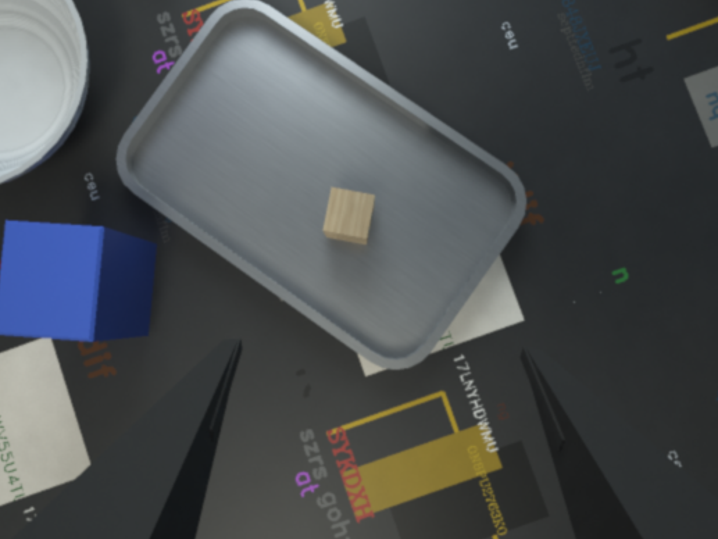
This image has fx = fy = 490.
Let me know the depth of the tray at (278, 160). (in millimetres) 269 mm
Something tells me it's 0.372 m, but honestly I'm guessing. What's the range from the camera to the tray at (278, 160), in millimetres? 269 mm
